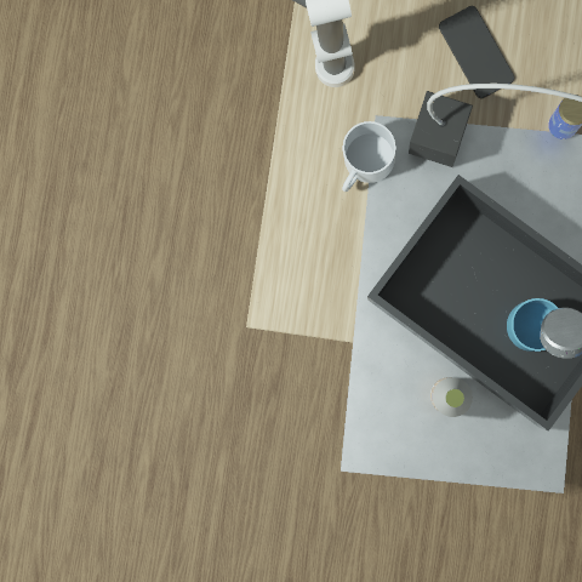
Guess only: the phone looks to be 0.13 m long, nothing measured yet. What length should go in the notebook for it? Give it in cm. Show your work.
Depth ≈ 214.1 cm
Edge pixels: (455, 13), (494, 83)
Size in pixels = √((494 − 455)² + (83 − 13)²) = 80 px
Focal length ≈ 1180 px
Physical size = depth × size in pixels / focal length = 214.1 × 80 / 1180 = 14.5 cm
